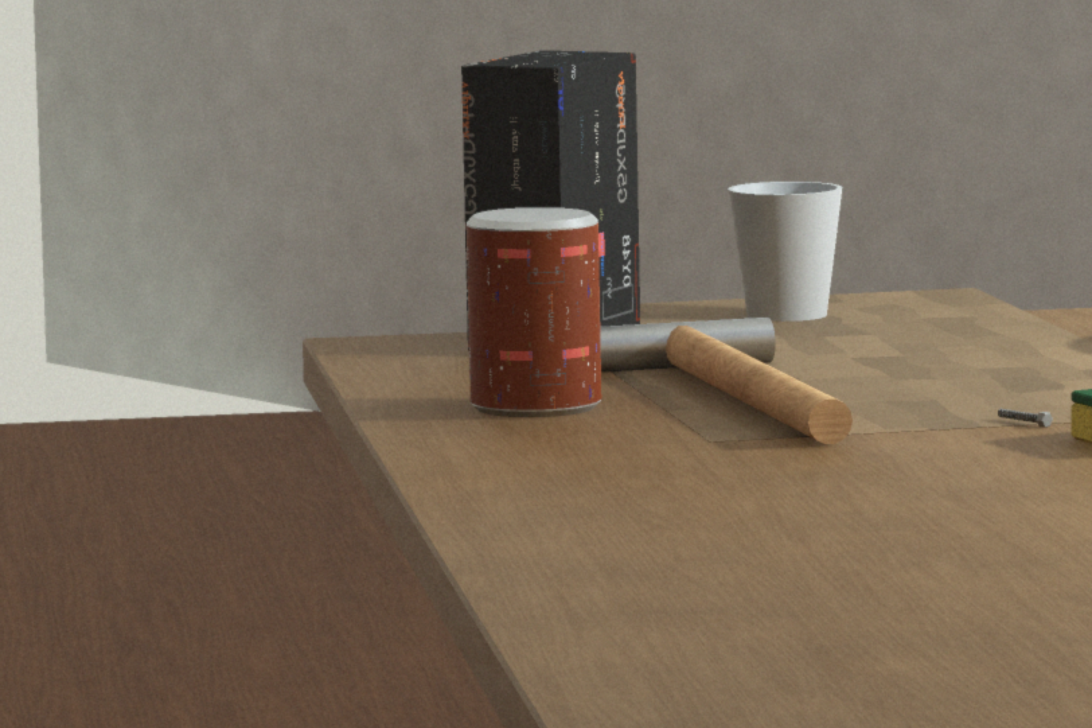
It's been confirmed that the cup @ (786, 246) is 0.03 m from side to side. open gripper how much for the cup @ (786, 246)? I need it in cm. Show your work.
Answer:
Real size ≈ 3.0 cm (your figure)
There's nothing to calculate: the width is 3.0 cm.
